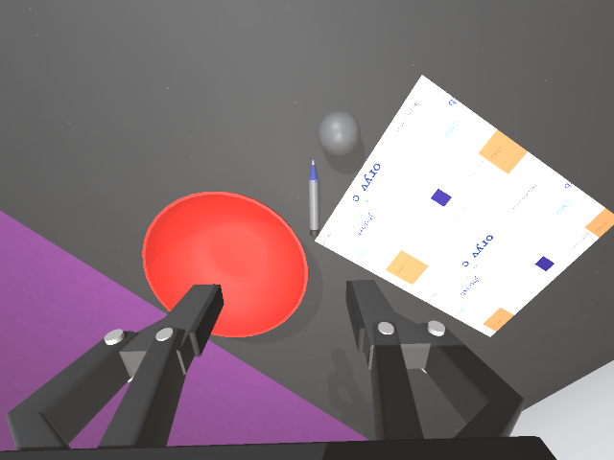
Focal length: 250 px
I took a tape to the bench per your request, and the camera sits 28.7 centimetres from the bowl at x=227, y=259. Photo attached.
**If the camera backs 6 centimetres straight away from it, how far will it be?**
34.7 centimetres.

